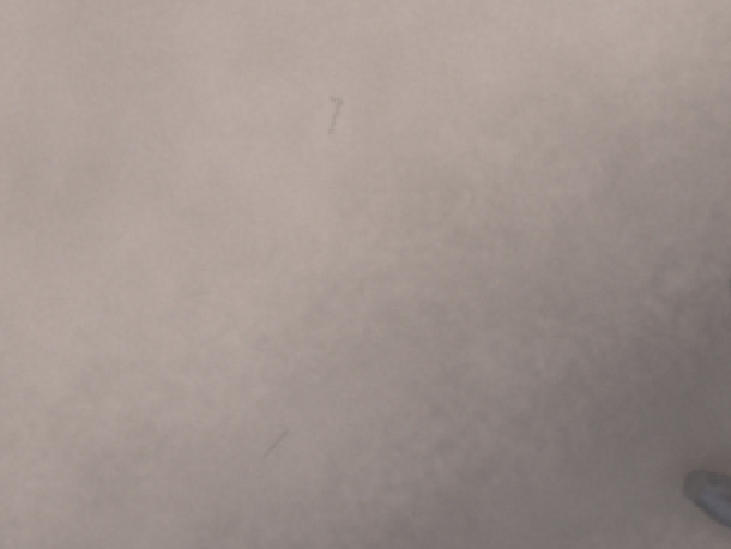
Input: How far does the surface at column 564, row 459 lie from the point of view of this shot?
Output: approximately 14.9 cm
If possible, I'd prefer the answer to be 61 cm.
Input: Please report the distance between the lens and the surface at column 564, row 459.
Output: approximately 14.9 cm
